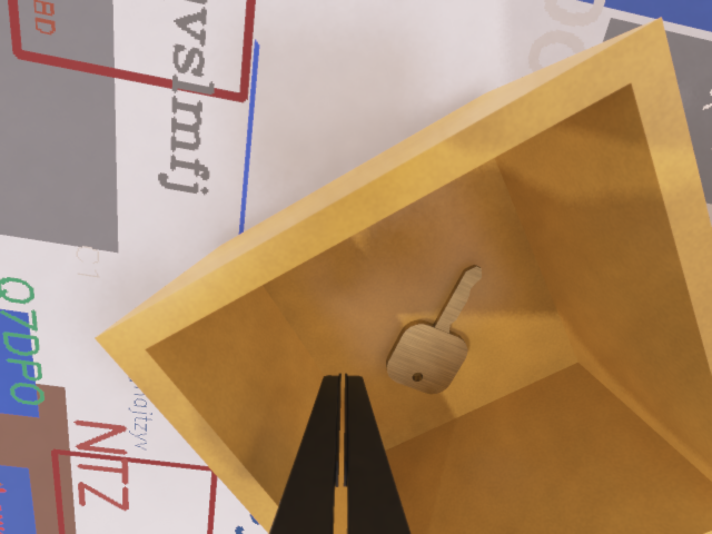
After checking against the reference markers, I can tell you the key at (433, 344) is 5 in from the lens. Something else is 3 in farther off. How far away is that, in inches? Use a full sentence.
It works out to 8 in.
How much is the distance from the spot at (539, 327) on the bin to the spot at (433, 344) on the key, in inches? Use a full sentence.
The Euclidean distance from the spot at (539, 327) on the bin to the spot at (433, 344) on the key measures 1.6 in.
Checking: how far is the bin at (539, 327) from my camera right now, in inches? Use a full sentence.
The distance from the camera to the bin at (539, 327) is 5.1 in.
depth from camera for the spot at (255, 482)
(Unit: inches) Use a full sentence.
Measured from the camera, the spot at (255, 482) is 2.8 in away.
